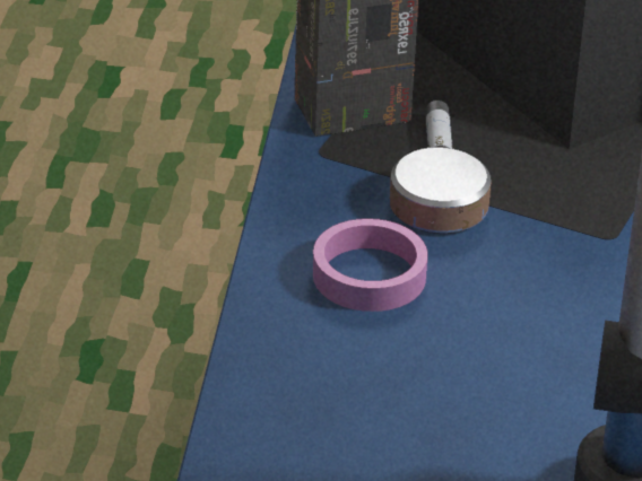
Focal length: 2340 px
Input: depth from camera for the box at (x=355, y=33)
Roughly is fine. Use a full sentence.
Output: The distance between the lens and the box at (x=355, y=33) is 2 meters.
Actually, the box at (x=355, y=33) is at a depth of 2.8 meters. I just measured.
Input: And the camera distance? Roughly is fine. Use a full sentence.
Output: The z-distance from the camera to the box at (x=355, y=33) is 2.8 meters.
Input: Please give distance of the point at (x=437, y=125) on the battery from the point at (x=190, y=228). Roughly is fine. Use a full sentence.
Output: The segment joining the point at (x=437, y=125) on the battery and the point at (x=190, y=228) has a length of 1.4 meters.
